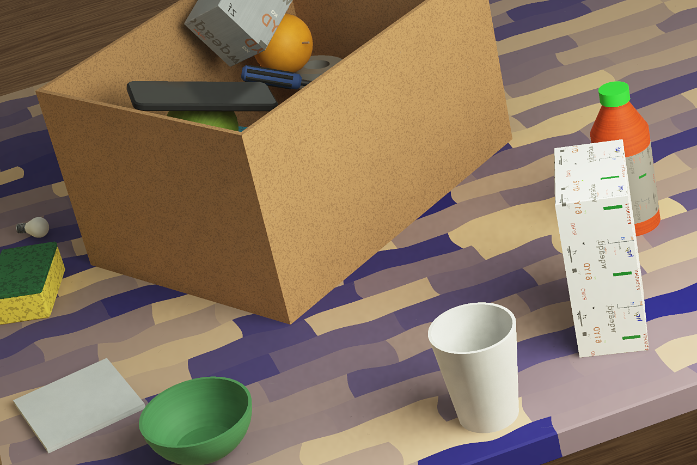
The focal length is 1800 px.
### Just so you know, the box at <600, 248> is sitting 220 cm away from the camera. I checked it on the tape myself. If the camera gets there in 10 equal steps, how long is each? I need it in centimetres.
22 cm

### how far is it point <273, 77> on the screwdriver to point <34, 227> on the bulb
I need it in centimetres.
45 cm

